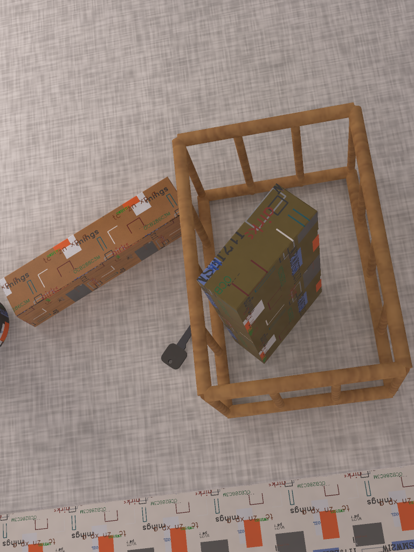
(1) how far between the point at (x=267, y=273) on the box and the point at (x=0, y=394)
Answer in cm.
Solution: That's roughly 35 cm.
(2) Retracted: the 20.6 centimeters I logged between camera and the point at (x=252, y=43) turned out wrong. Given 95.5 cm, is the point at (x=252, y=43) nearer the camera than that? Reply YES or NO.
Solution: YES.
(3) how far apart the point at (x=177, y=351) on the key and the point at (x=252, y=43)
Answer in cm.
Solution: Roughly 34.4 cm.
